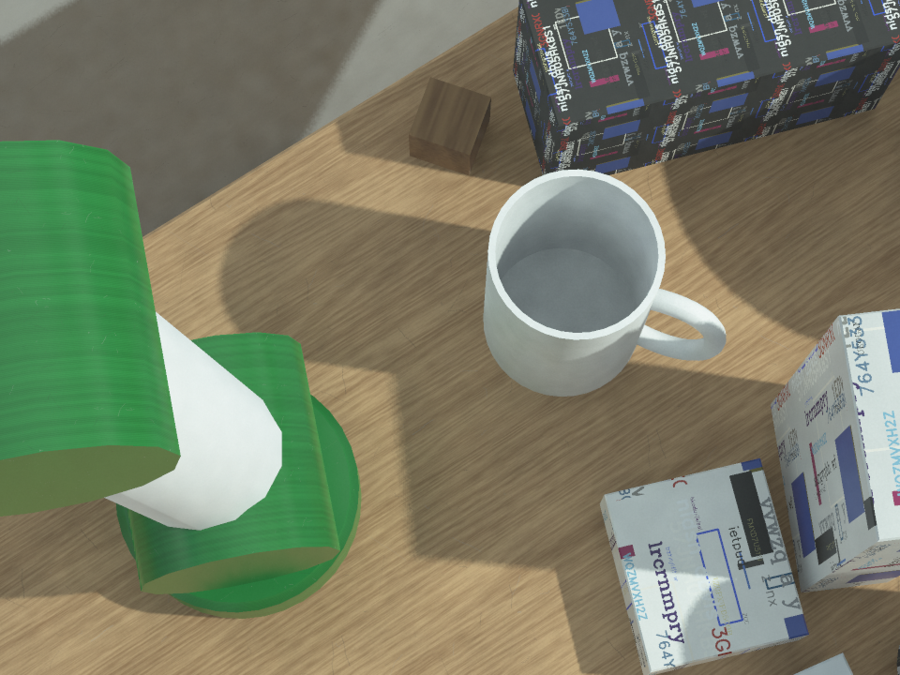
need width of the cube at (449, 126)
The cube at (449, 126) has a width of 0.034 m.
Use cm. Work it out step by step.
Physical size = 3.4 cm (as stated)
Answer: 3.4 cm
